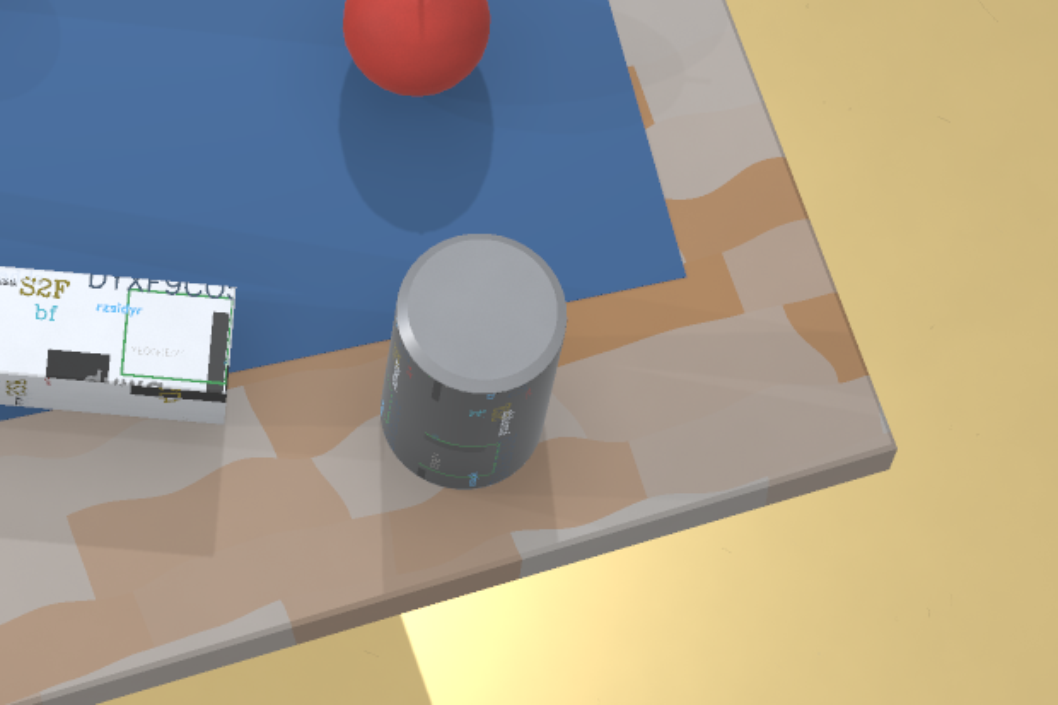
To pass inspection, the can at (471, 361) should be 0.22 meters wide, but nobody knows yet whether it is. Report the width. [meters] ~0.06 meters
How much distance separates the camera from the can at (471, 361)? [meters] ~2.44 meters
